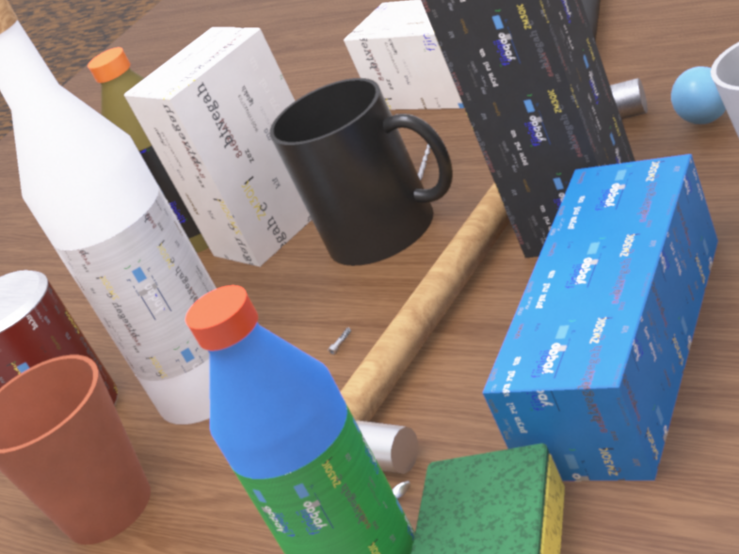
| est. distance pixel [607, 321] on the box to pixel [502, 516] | 11.7 centimetres |
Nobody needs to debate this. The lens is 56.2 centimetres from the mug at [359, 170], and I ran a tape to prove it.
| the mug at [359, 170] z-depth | 56.2 centimetres |
